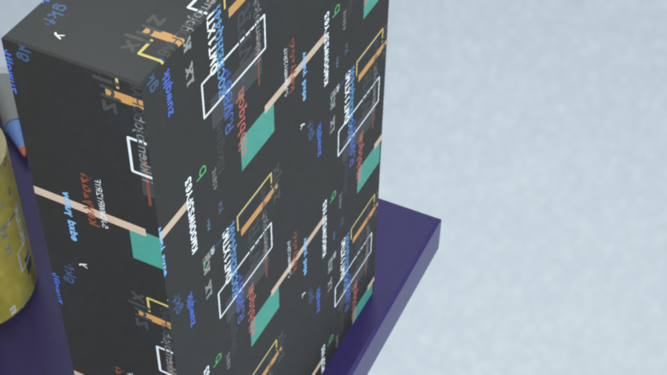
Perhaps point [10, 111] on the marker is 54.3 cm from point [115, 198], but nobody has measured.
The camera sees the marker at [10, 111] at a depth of 80.7 cm.
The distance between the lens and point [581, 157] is 207.8 cm.
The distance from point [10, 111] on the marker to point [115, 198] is 40.2 cm.
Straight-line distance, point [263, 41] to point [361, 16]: 9.8 cm.
